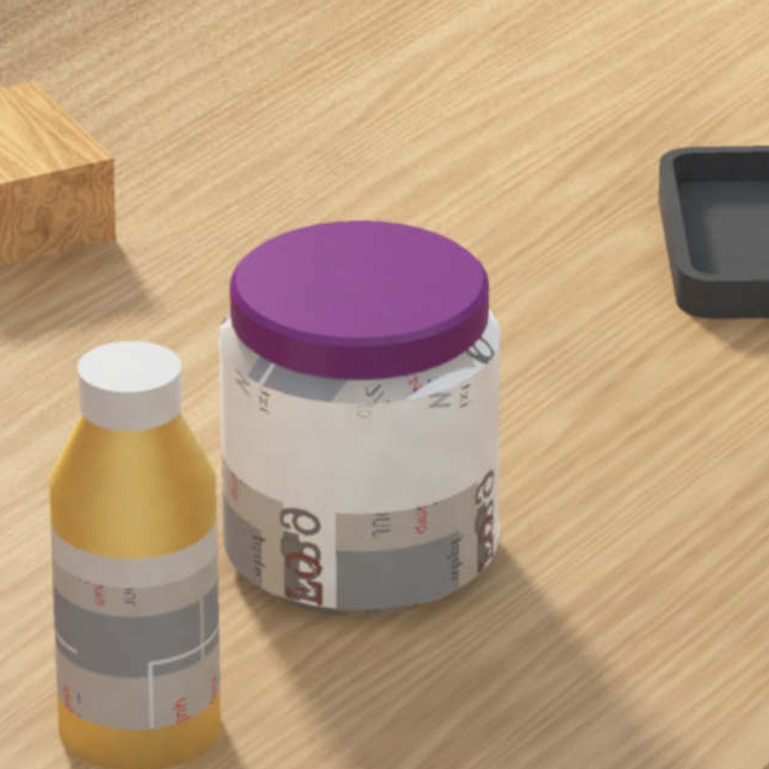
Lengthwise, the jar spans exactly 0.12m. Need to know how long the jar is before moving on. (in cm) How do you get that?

True size ~ 12.0 cm (as stated)
No estimate is needed, so the answer is 12.0 cm.
